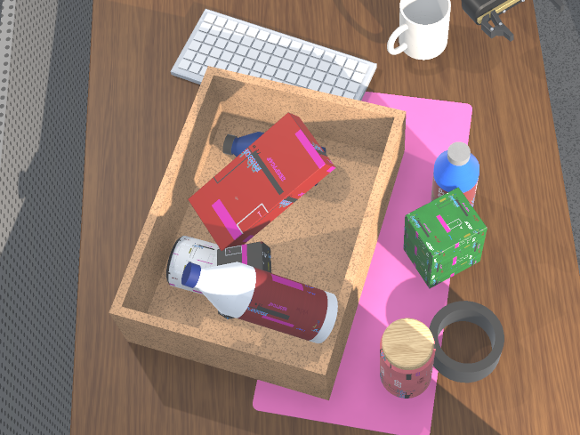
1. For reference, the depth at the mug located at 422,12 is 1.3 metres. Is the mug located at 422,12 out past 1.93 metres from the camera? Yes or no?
No.
